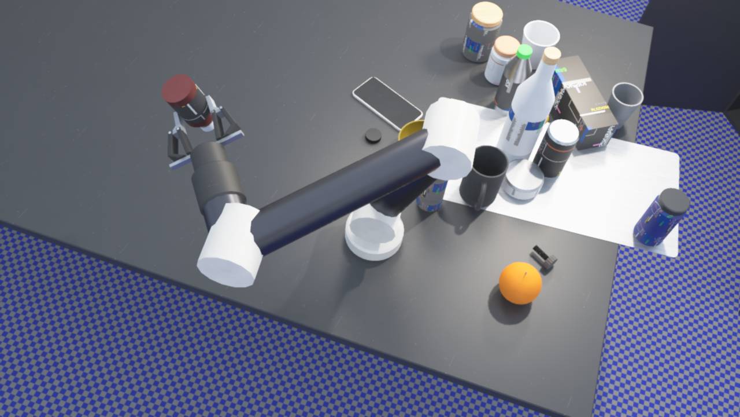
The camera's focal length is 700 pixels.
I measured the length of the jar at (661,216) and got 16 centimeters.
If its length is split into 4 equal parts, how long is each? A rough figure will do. Going by the figure you gave, it's 4 centimeters.
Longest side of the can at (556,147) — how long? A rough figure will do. It's 14 centimeters long.
